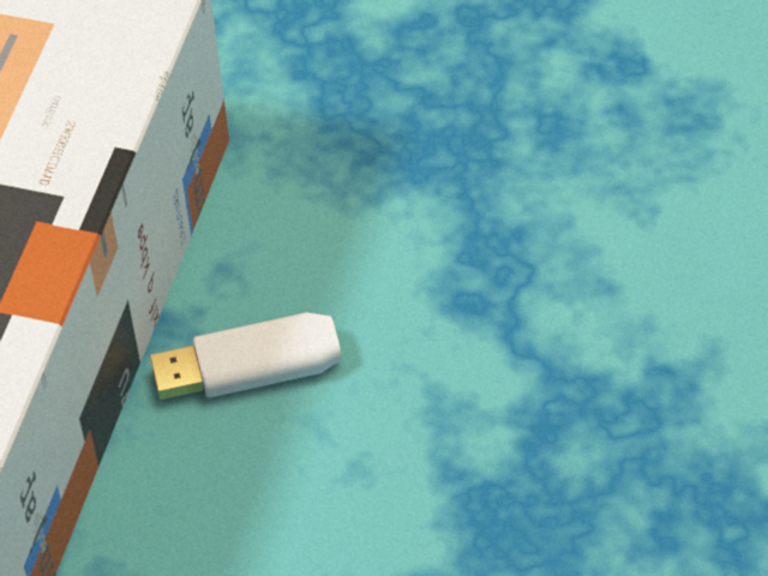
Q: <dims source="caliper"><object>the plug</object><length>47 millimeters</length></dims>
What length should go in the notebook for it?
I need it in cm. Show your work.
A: Real span: about 4.7 cm (from the question)
Answer: 4.7 cm
